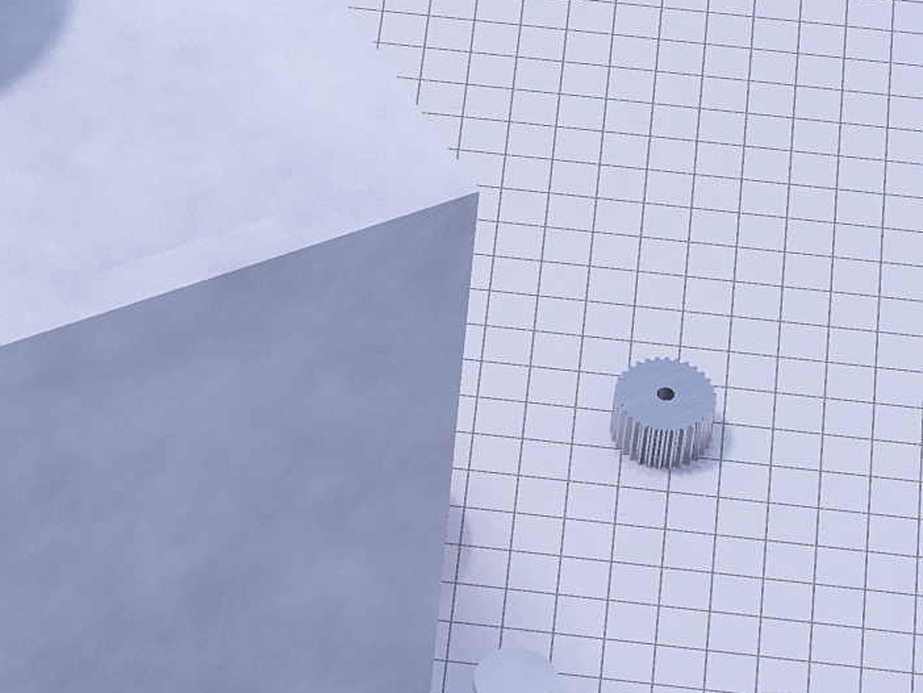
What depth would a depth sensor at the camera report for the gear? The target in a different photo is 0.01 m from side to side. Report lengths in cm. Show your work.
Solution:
Real size ~ 4.0 cm
Opposite edges: (613, 406), (713, 421)
Size in the image = sqrt((713 - 613)**2 + (421 - 406)**2) = 101 px
Focal length ~ 5270 px
Depth = focal length * real size / size in the image = 5270 * 4.0 / 101 = 208.7 cm
